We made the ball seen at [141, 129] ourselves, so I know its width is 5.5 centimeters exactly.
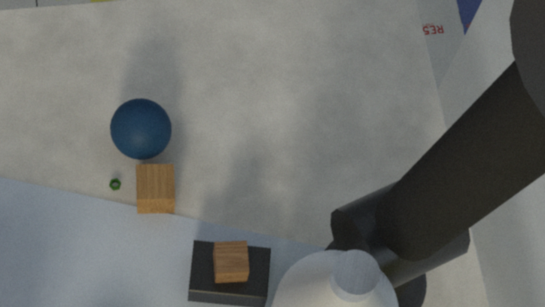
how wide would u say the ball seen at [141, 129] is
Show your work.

Real size = 5.5 cm (given)
There's nothing to calculate: the width is 5.5 cm.
